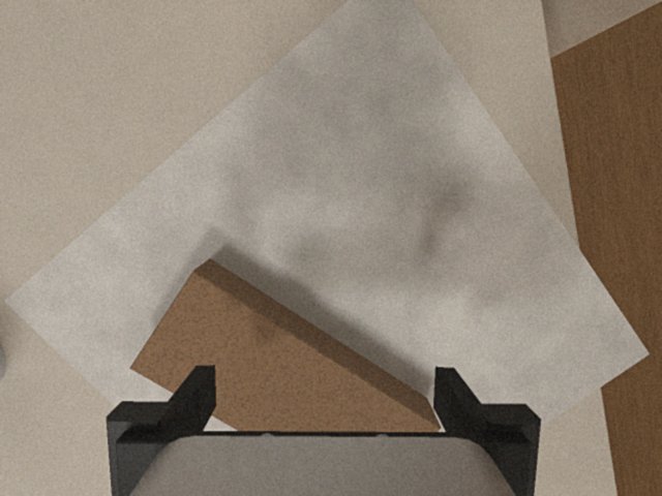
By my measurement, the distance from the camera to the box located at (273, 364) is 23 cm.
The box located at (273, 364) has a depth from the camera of 23 cm.
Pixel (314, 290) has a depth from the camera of 25.8 cm.
